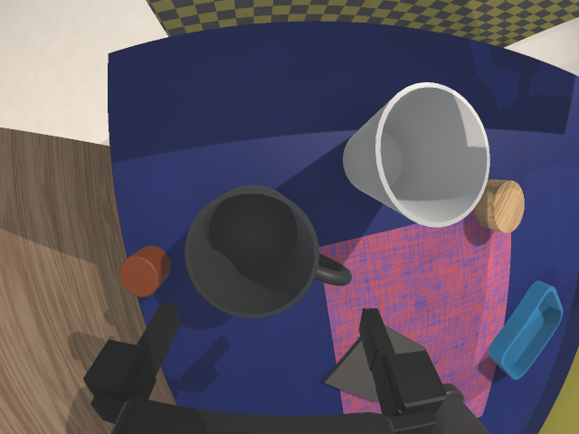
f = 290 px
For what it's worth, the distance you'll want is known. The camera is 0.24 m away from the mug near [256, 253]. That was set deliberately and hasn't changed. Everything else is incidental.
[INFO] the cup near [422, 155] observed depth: 0.22 m.
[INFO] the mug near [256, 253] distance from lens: 0.24 m.
